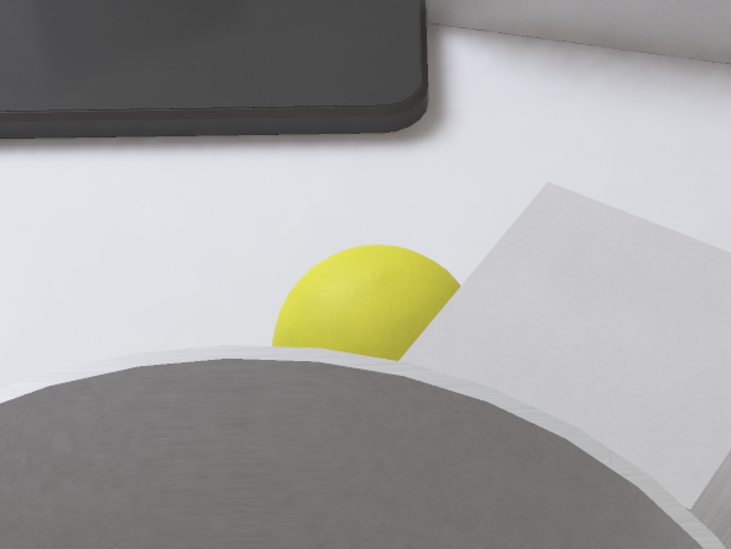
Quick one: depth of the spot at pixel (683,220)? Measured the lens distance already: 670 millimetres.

The camera is separated from the spot at pixel (683,220) by 670 millimetres.

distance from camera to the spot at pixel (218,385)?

In camera coordinates, the spot at pixel (218,385) has a depth of 478 millimetres.

